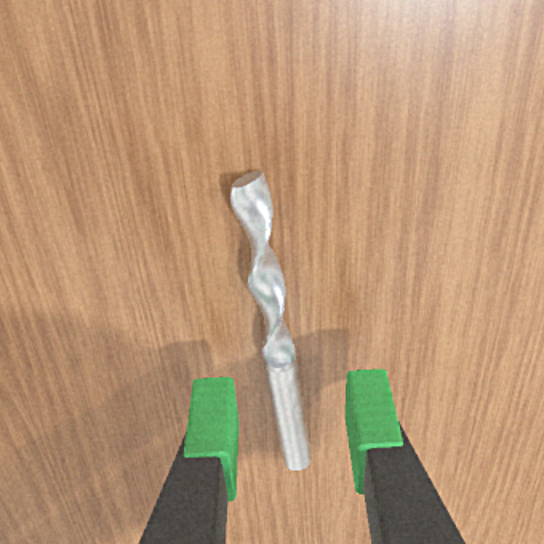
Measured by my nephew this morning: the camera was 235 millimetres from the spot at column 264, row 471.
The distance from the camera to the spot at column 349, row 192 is 164 millimetres.
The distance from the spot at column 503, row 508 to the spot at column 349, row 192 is 187 millimetres.
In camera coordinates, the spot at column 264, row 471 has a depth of 235 millimetres.
